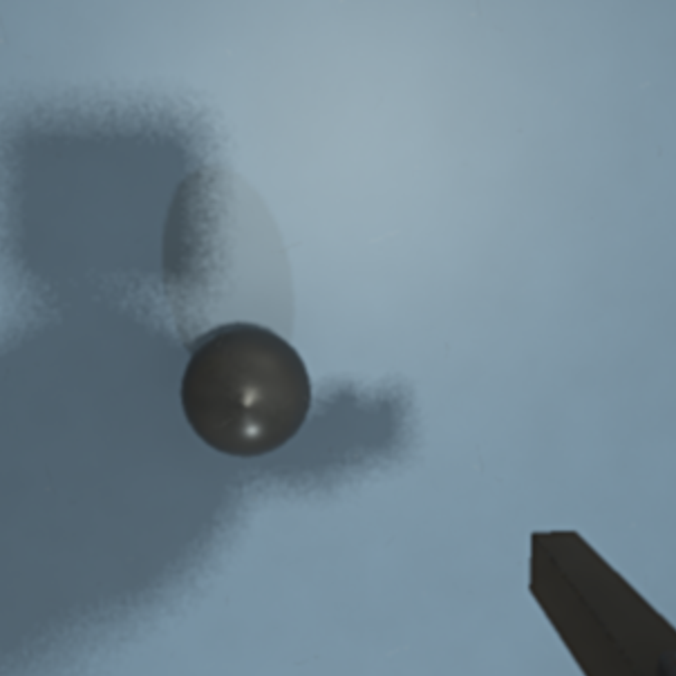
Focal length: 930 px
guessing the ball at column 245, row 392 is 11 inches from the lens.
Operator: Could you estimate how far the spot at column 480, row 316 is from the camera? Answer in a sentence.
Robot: The spot at column 480, row 316 is at a depth of 12.9 inches.
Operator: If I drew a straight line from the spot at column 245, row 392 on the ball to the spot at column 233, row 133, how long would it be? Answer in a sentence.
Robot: Between the spot at column 245, row 392 on the ball and the spot at column 233, row 133, the distance is 3.5 inches.
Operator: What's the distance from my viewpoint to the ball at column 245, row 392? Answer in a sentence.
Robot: Relative to the camera, the ball at column 245, row 392 sits at a depth of 11.1 inches.
